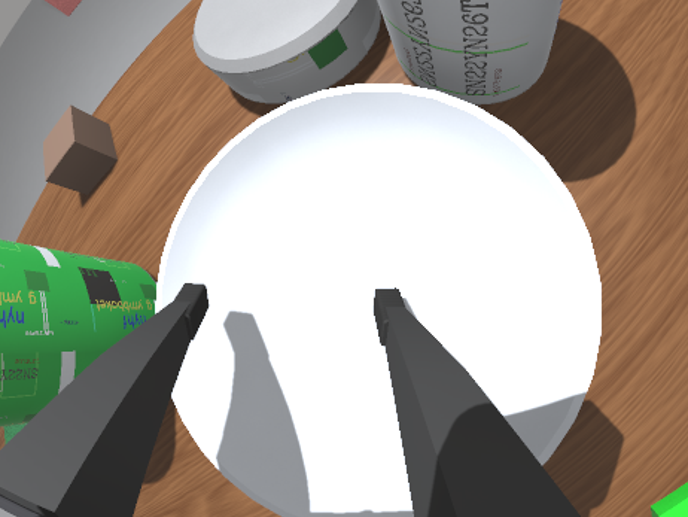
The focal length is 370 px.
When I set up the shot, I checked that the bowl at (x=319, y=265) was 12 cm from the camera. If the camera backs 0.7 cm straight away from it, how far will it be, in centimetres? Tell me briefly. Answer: Going by the figure you gave, it's 12.7 cm.
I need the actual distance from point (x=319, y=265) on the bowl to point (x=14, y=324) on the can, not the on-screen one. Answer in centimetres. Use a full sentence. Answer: Measured in 3D, the distance from point (x=319, y=265) on the bowl to point (x=14, y=324) on the can is 9.7 cm.
